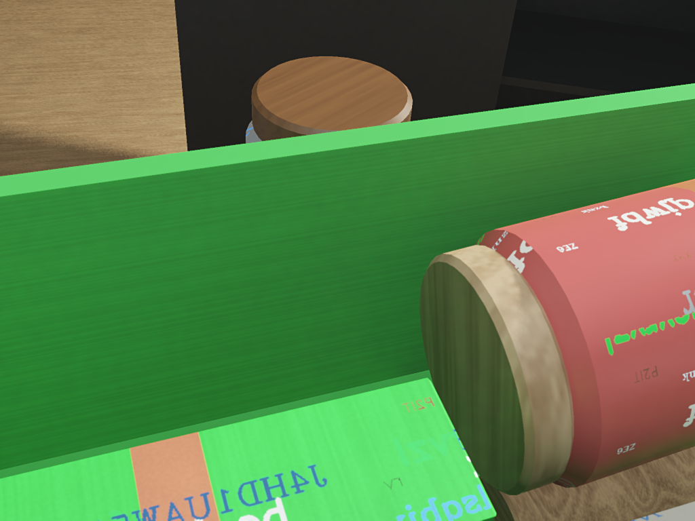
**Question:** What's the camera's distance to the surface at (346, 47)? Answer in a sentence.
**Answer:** It's 101 centimetres away.

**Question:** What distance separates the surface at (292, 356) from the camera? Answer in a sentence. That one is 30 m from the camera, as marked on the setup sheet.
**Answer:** That 30 m doesn't fit this picture. I'd estimate 30 centimetres.

